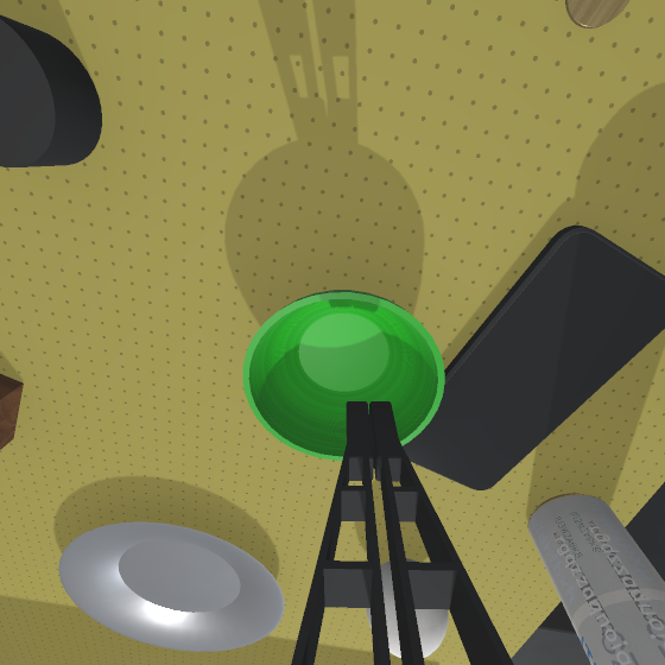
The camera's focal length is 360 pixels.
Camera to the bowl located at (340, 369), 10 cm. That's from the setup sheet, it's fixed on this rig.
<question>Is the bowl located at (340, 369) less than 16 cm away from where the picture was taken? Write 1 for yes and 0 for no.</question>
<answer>1</answer>
